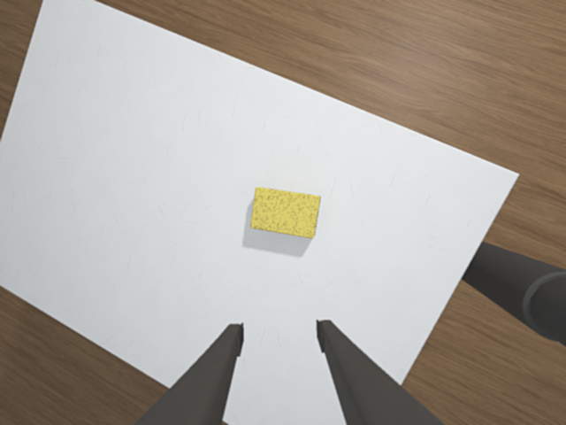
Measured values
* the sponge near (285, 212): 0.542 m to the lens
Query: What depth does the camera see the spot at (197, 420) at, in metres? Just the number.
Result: 0.088
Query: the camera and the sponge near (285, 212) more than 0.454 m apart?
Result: yes
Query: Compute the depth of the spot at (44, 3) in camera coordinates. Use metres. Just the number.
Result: 0.646
